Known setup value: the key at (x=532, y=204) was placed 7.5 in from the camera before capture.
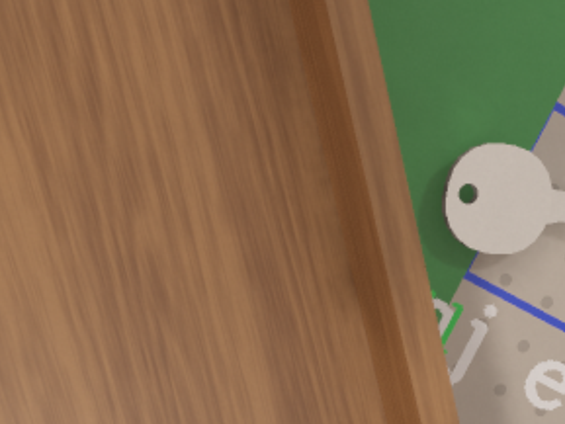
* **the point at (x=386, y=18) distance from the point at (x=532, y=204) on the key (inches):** 1.9
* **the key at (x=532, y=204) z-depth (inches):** 7.5
